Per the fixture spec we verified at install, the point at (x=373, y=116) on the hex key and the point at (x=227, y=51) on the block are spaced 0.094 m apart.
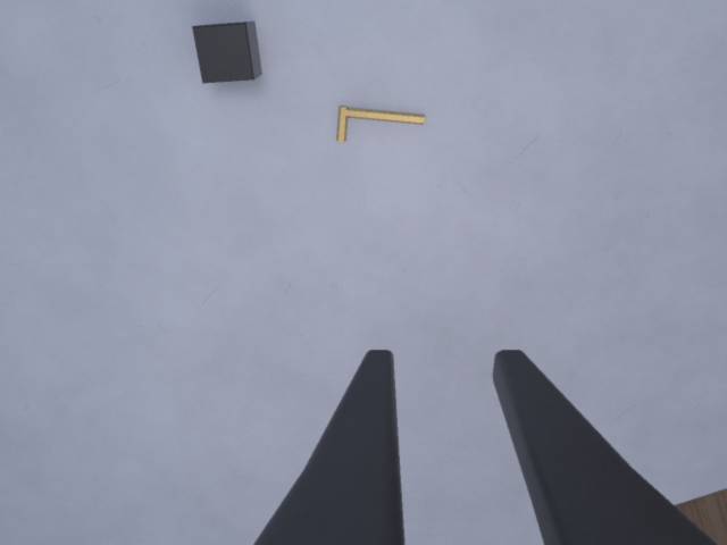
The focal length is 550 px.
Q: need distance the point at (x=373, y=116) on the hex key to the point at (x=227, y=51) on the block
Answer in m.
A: 0.094 m
